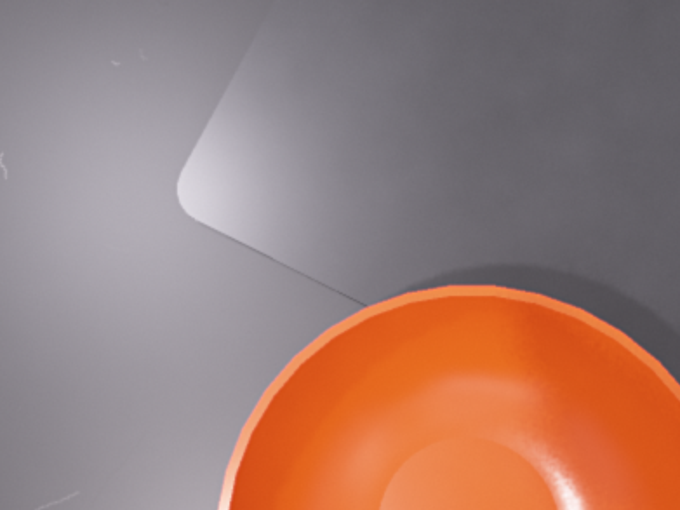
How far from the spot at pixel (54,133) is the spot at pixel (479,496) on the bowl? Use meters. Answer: 0.216
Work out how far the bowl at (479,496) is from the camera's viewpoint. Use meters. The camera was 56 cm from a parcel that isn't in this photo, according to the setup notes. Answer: 0.342
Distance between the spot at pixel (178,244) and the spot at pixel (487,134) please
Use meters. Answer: 0.126
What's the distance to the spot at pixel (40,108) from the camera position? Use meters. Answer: 0.39
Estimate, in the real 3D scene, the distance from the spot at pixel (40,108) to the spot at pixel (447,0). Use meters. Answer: 0.168
